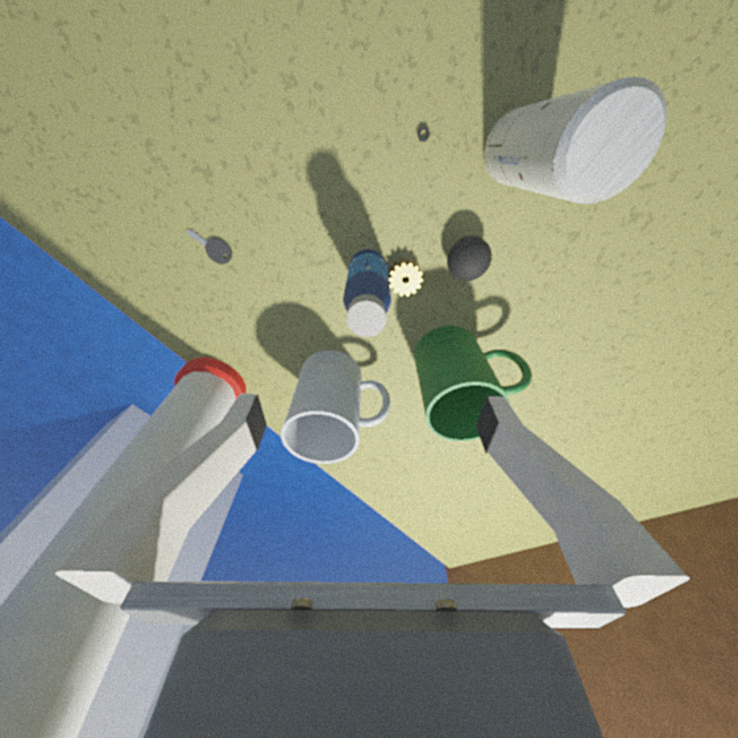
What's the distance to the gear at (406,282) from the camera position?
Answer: Approx. 31.9 cm.
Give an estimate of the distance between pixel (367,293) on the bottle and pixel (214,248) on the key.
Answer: Approx. 19 cm.
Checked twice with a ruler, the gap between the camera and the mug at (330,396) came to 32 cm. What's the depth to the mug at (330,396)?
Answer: 32 cm.
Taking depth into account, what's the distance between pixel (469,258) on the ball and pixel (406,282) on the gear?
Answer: Approx. 6.9 cm.
